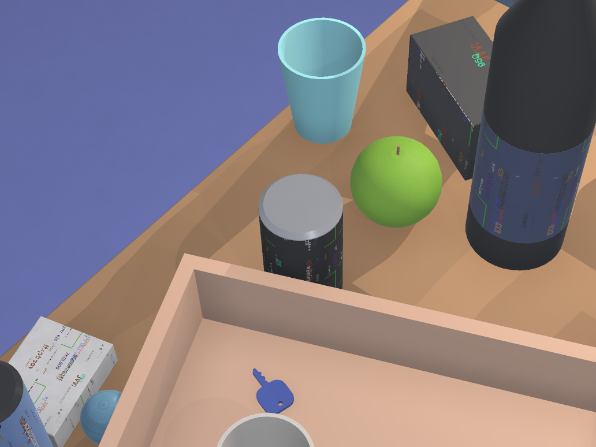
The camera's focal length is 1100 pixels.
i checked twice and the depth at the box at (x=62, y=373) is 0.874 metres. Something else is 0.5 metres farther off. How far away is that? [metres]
1.374 metres
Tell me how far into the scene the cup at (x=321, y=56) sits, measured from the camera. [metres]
about 1.041 metres
